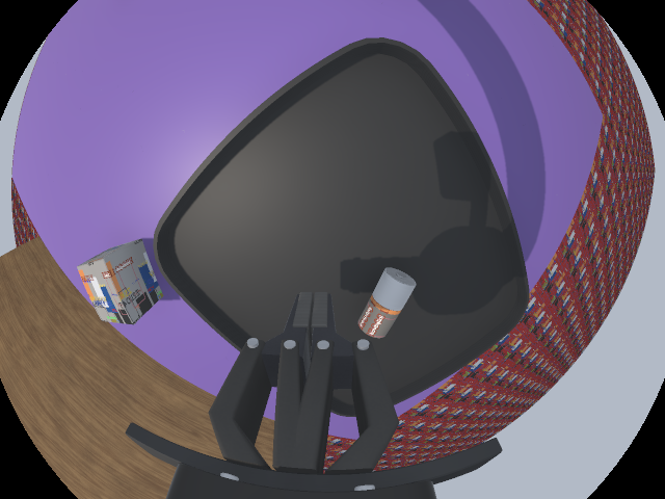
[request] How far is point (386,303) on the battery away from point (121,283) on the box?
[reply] As the crow flies, point (386,303) on the battery to point (121,283) on the box is 21.6 centimetres.
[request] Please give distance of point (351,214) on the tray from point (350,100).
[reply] Measured point to point, point (351,214) on the tray and point (350,100) are 8 centimetres apart.
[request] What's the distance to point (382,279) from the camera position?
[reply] Point (382,279) is at a depth of 15.4 centimetres.
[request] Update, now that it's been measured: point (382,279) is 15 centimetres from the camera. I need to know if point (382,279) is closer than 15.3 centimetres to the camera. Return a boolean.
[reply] true
